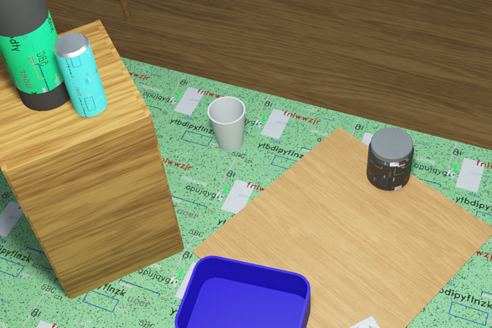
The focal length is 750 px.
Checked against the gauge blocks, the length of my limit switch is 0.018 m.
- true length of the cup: 0.12 m
